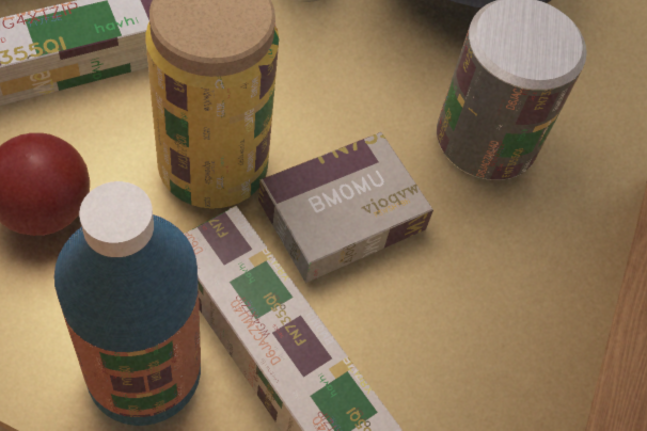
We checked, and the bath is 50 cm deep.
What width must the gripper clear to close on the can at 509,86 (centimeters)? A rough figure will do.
approximately 7 cm
